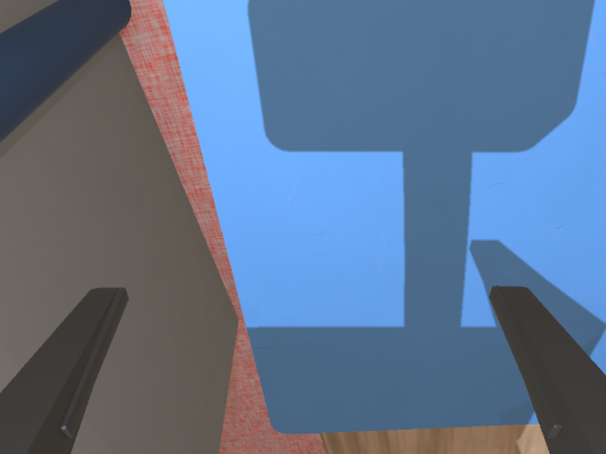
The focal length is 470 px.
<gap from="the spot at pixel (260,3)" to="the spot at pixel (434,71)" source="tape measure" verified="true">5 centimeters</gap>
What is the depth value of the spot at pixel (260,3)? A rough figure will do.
12 centimeters
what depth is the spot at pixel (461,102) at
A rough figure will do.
14 centimeters
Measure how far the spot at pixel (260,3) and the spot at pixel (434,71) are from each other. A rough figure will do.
5 centimeters
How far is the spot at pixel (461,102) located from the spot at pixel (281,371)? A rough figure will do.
14 centimeters
